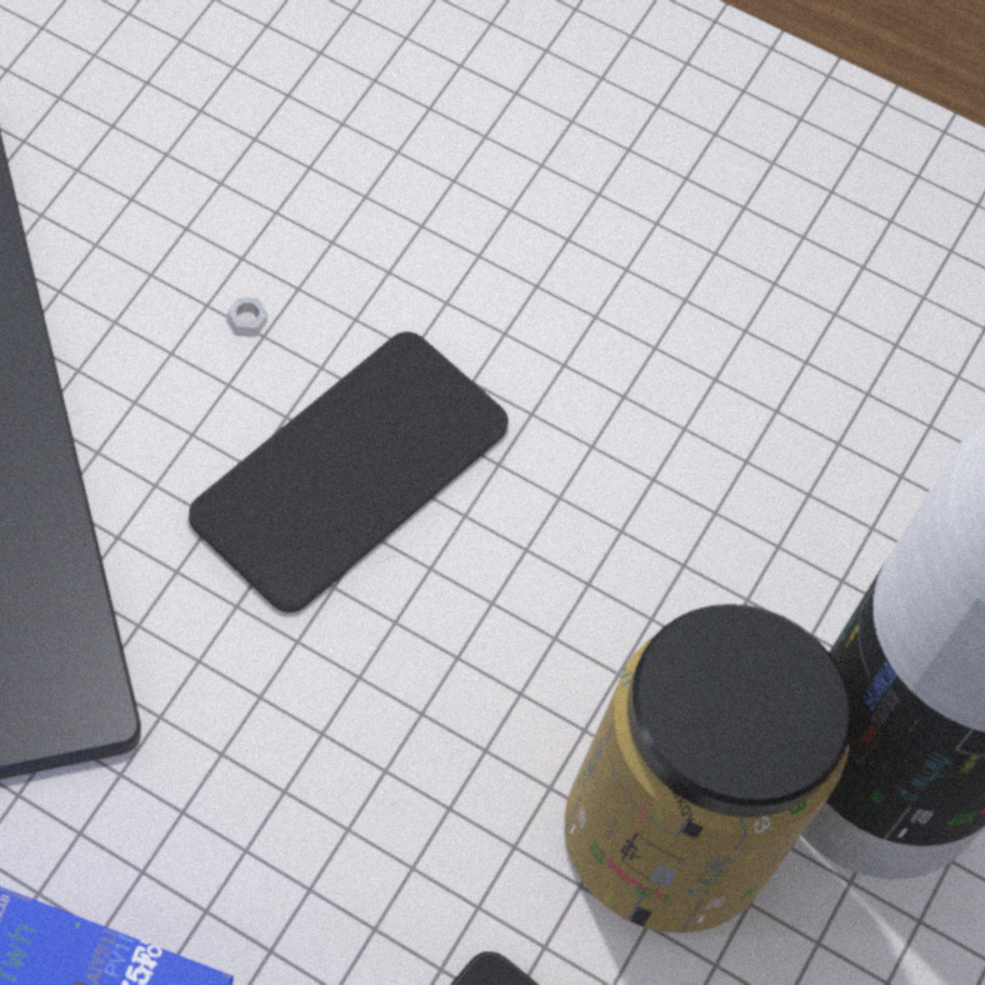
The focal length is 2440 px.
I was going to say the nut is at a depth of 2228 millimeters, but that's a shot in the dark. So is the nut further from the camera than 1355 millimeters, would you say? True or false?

False

